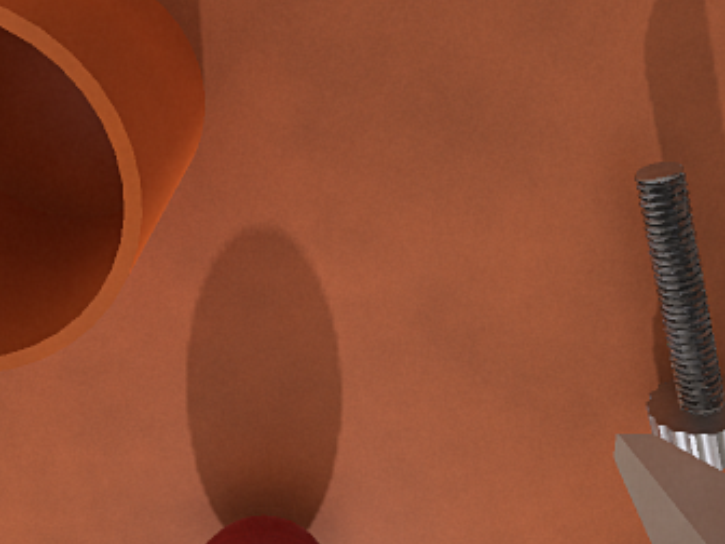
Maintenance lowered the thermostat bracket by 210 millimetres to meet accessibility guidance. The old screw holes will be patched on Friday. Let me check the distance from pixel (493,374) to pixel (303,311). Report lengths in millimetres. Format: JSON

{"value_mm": 58}

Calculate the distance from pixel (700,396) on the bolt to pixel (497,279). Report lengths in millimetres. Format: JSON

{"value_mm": 60}

